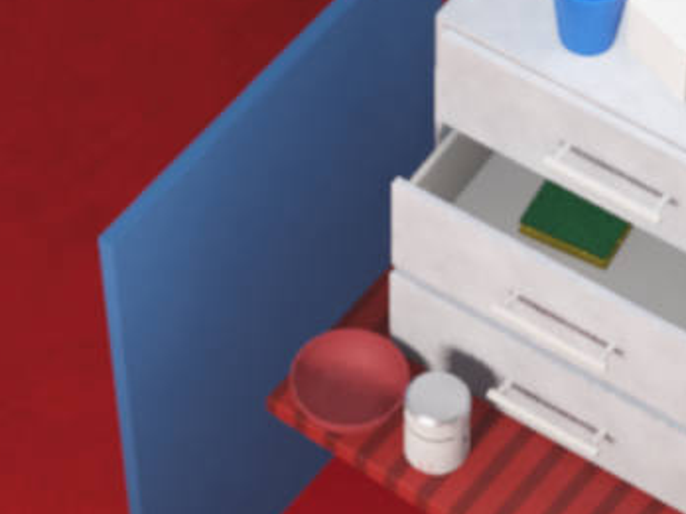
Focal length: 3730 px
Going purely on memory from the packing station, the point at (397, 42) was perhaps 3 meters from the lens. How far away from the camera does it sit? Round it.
4.7 meters
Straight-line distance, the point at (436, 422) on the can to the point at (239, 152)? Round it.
0.5 meters
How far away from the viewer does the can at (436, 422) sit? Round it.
4.2 meters
